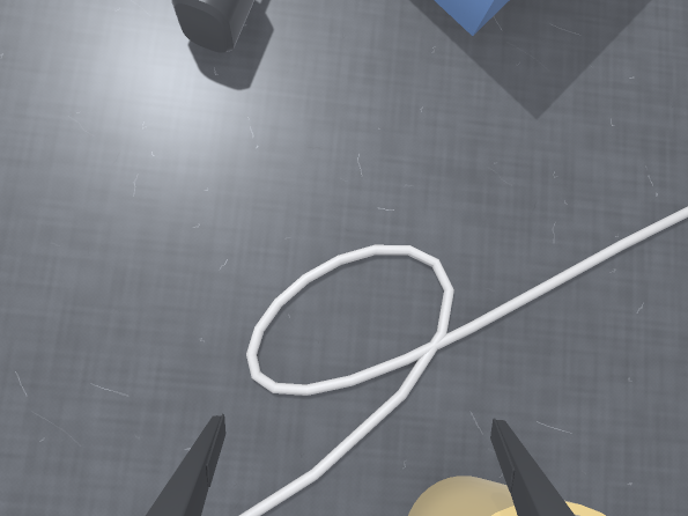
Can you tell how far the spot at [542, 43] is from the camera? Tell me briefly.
28 cm or so.
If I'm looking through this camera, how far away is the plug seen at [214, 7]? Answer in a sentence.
I'd estimate 22.8 cm.
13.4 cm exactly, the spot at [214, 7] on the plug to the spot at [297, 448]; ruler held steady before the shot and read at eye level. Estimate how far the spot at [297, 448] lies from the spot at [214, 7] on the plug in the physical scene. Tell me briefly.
According to the information above, 13.4 cm.
